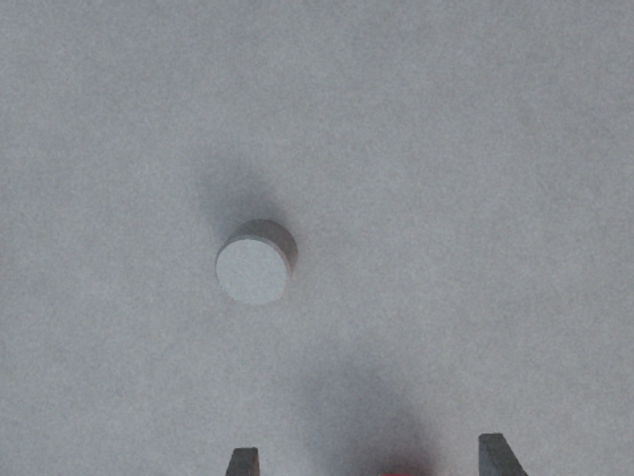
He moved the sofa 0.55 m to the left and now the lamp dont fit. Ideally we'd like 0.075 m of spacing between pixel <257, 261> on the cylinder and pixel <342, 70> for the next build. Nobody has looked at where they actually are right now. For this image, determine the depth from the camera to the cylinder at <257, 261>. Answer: 0.208 m
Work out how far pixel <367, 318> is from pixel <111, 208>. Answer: 0.125 m
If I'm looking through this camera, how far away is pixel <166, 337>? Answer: 0.254 m
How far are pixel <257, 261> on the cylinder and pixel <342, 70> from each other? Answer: 0.082 m
